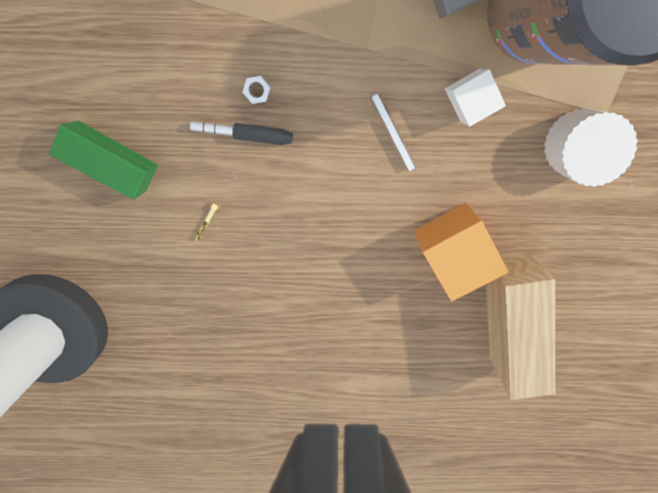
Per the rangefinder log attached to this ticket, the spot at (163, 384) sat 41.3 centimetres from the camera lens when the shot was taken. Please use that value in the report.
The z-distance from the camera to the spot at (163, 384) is 41.3 centimetres.
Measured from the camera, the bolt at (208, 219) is 35.1 centimetres away.
